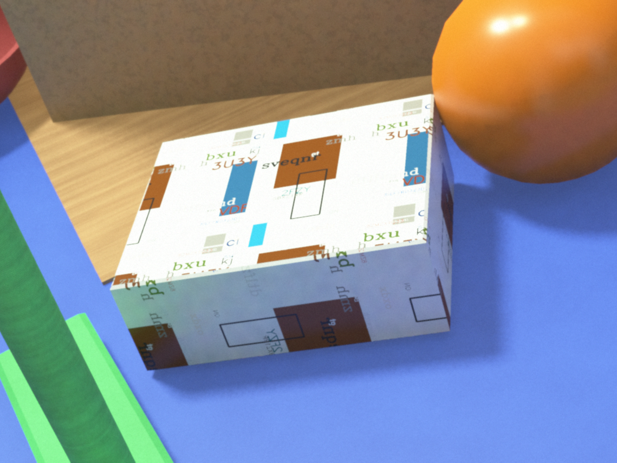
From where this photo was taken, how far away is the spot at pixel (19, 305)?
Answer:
0.266 meters
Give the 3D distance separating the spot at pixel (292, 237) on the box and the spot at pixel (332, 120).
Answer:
0.057 meters
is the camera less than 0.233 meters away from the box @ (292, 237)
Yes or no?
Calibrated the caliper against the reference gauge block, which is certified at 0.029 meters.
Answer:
no
